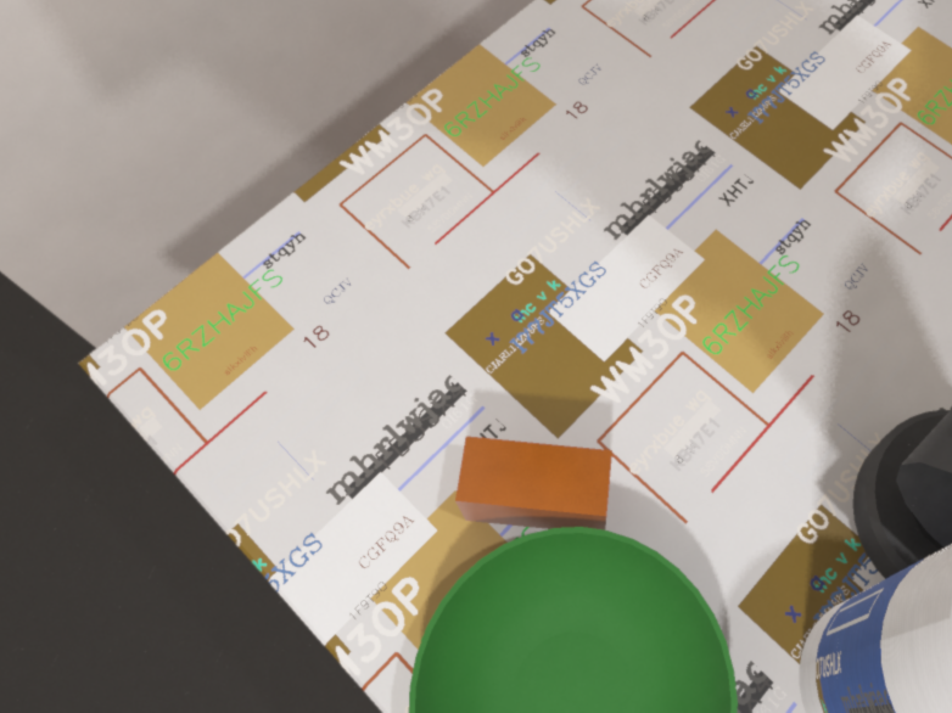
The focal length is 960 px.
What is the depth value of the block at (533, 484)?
49 cm
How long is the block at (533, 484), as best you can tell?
7.7 cm
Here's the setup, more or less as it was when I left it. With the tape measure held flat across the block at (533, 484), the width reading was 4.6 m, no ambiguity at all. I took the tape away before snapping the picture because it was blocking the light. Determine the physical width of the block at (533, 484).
I think there's been a mix-up: it looks like 4.6 cm, not 4.6 m.
